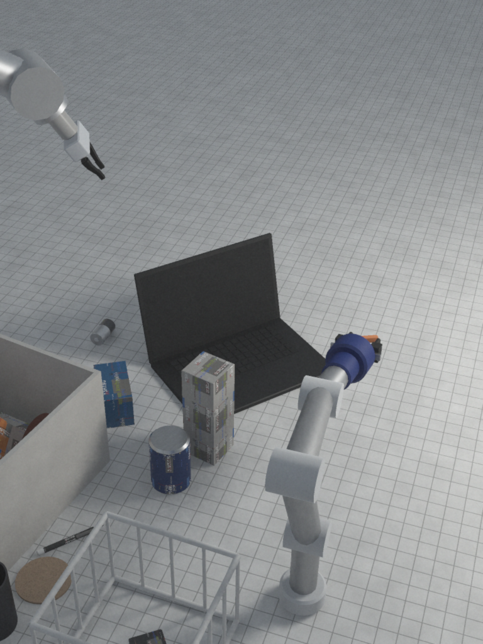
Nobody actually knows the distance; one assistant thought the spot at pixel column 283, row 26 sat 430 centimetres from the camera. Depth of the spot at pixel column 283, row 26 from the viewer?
383 centimetres.
